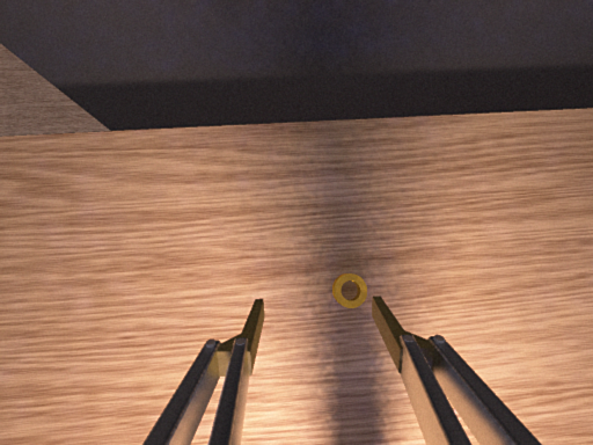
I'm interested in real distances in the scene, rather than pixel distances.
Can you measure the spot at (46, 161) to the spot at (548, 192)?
about 91.3 cm
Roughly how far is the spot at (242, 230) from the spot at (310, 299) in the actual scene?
about 16.6 cm
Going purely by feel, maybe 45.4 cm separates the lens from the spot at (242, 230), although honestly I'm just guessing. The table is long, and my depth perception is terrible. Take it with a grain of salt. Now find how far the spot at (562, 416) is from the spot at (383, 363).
about 29.5 cm
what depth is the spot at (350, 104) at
about 77.5 cm
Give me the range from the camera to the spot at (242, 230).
about 45.1 cm
